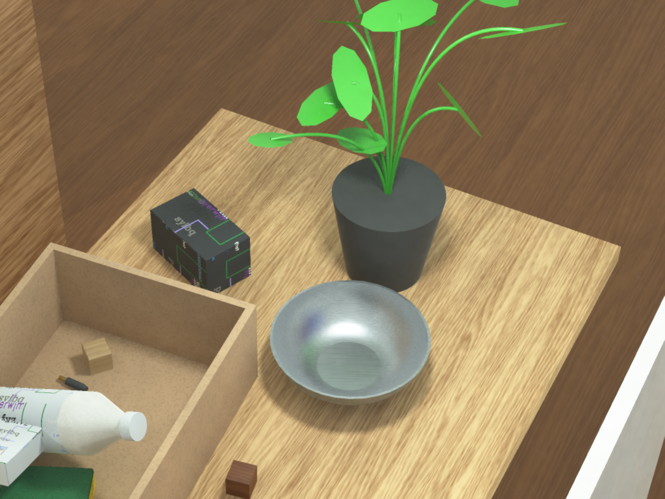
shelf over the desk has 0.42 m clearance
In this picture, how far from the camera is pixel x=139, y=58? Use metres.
3.7 m.
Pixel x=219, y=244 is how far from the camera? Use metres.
1.75 m.
